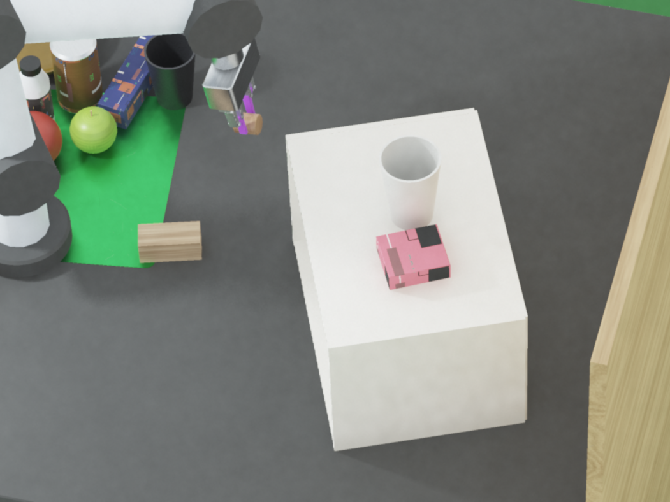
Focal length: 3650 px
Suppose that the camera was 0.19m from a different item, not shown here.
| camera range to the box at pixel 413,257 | 4.76m |
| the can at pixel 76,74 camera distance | 5.2m |
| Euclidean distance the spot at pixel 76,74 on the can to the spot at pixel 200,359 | 0.49m |
